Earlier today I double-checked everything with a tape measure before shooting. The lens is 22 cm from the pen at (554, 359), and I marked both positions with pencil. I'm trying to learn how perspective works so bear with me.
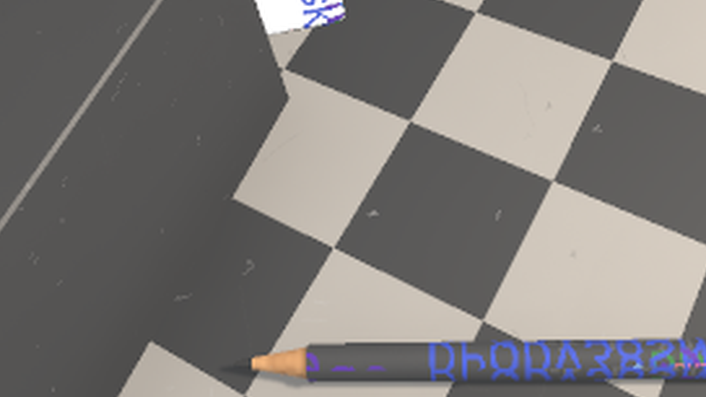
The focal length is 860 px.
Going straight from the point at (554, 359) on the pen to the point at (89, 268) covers 11.5 cm.
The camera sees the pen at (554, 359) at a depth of 22 cm.
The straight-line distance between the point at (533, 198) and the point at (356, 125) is 5.9 cm.
